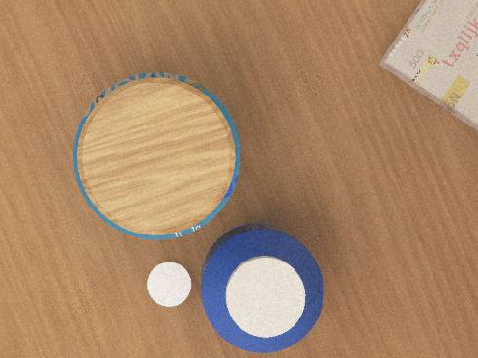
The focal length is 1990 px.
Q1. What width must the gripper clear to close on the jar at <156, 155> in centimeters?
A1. 6.3 centimeters.

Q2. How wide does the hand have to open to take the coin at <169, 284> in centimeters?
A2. 1.9 centimeters.

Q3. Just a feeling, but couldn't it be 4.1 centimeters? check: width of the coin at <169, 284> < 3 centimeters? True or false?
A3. True.

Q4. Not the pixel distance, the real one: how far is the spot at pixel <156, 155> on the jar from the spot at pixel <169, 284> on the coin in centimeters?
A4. 13.9 centimeters.

